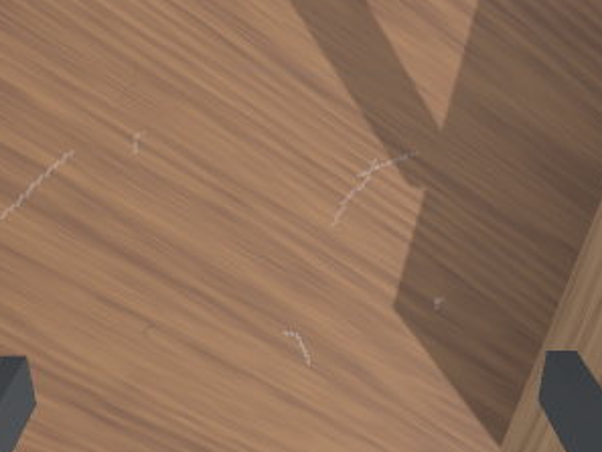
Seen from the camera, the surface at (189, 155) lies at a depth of 130 millimeters.
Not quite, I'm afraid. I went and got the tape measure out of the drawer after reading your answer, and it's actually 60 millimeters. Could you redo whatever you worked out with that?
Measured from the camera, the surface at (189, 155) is 60 millimeters away.
